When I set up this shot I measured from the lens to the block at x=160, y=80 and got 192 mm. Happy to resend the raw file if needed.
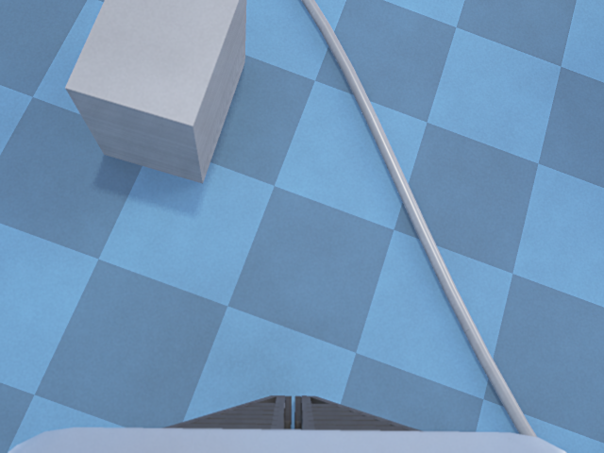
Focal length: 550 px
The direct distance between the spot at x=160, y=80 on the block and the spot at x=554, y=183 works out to 186 mm.
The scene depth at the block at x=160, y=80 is 192 mm.
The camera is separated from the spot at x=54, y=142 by 241 mm.
